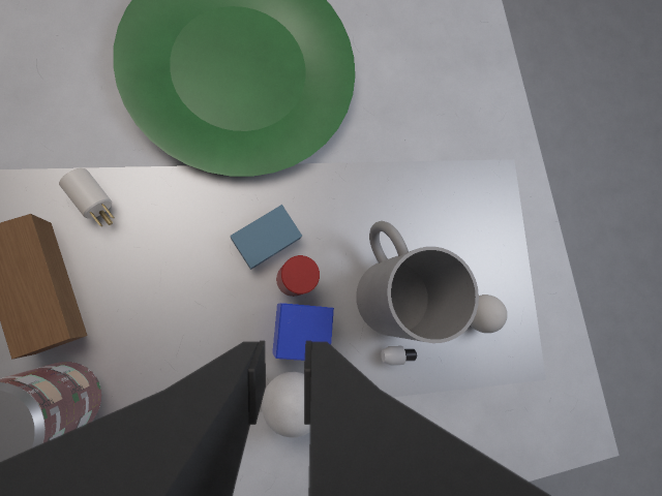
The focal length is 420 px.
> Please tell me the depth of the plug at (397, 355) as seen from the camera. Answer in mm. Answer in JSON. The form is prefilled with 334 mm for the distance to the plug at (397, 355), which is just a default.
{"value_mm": 424}
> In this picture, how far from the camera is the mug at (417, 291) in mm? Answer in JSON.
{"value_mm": 454}
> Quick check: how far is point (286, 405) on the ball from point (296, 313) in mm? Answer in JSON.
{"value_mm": 78}
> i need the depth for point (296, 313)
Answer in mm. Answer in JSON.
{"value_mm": 381}
